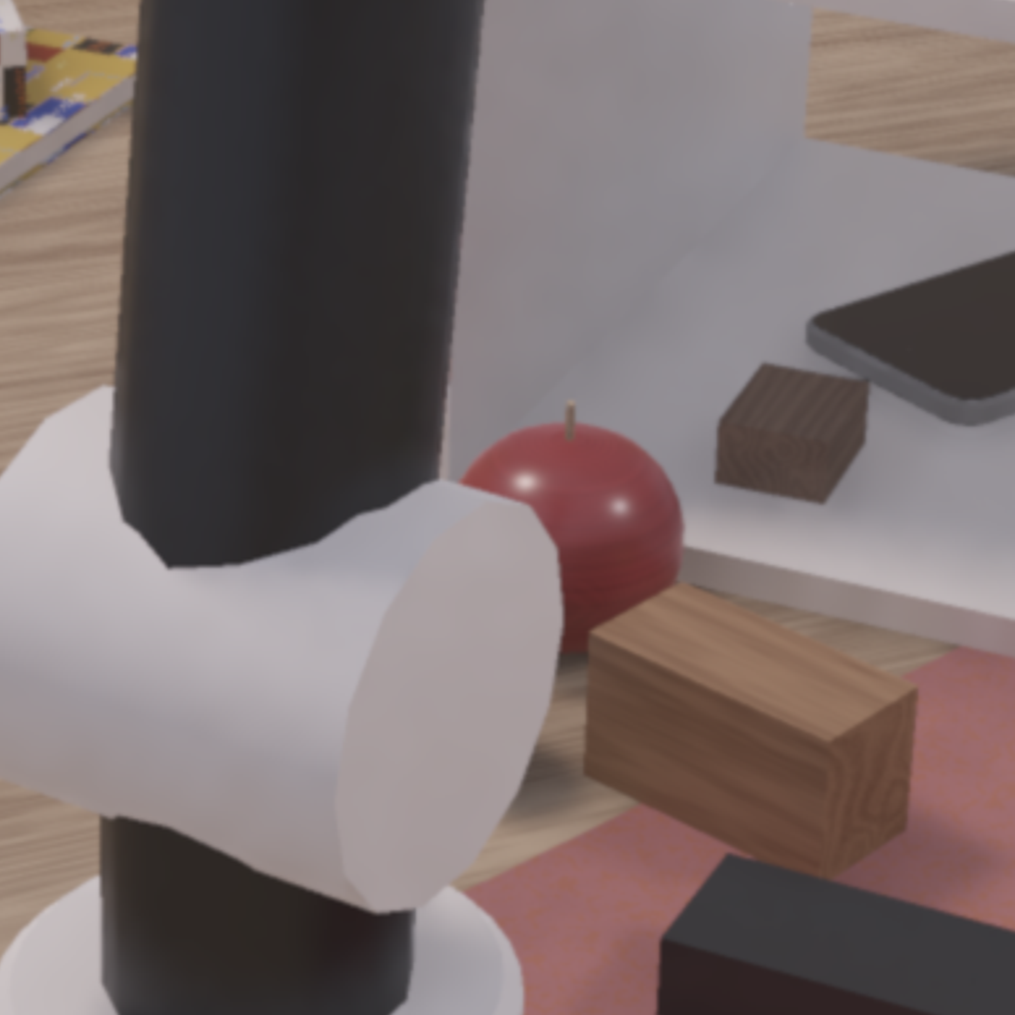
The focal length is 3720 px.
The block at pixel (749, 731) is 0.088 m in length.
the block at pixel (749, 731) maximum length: 0.088 m.
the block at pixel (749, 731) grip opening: 0.055 m.
